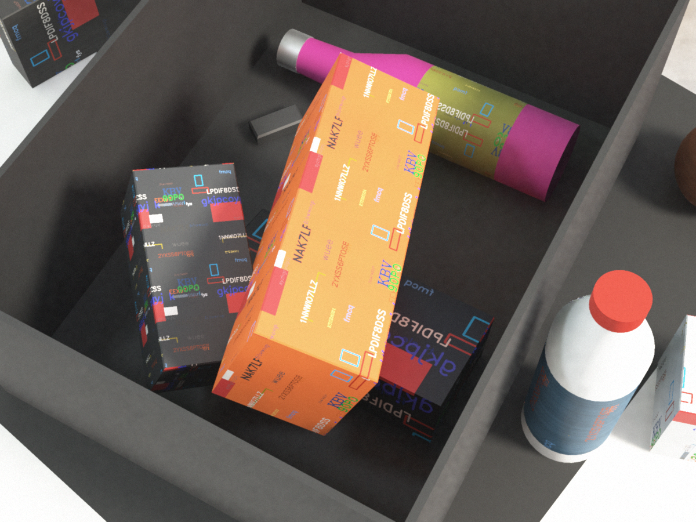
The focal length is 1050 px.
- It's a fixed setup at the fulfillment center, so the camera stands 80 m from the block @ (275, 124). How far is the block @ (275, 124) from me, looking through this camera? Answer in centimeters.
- I think there's been a mix-up: it looks like 80.4 centimeters, not 80 m.
